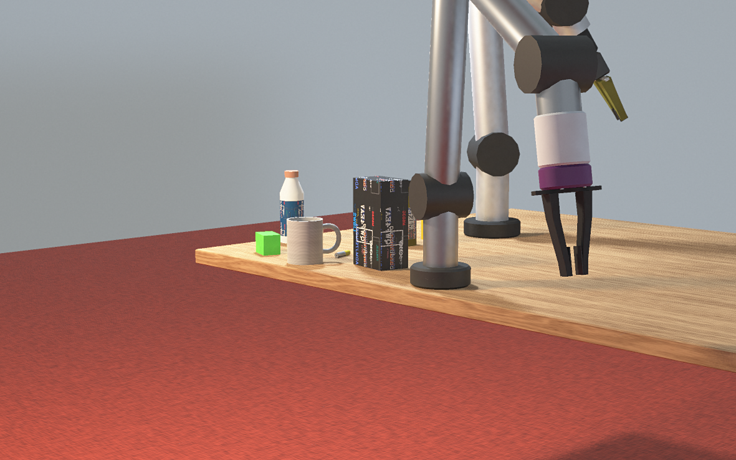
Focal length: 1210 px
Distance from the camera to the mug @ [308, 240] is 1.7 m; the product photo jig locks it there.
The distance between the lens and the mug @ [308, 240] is 1.7 m.
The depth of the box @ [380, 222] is 1.65 m.
